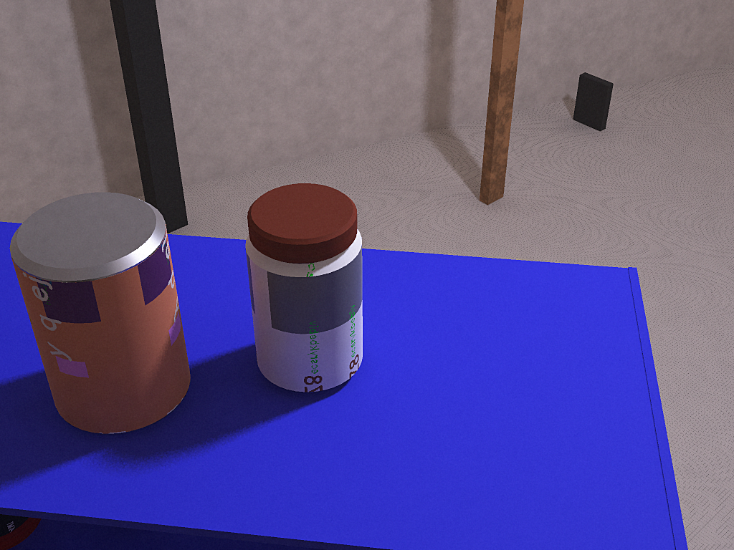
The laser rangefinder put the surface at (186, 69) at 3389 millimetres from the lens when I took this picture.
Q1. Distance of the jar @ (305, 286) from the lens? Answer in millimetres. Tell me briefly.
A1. 494 millimetres.

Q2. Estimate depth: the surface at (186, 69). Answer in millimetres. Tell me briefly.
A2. You said it's 3389 millimetres.

